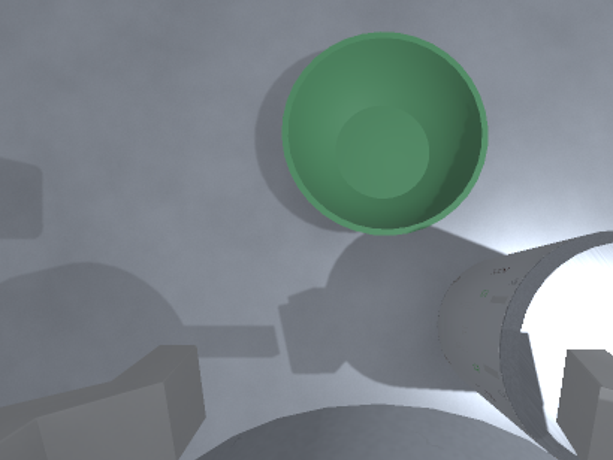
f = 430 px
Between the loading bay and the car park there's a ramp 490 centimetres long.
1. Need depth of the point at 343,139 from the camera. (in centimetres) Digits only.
23.8
